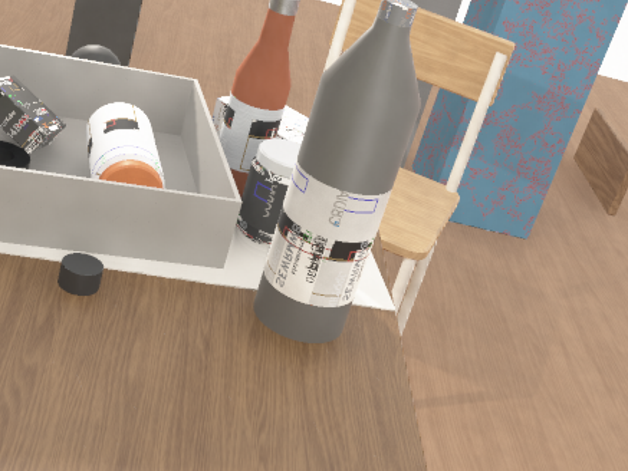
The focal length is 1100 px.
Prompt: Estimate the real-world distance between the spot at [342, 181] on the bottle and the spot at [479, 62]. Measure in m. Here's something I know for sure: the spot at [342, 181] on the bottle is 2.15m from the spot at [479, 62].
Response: 2.15m

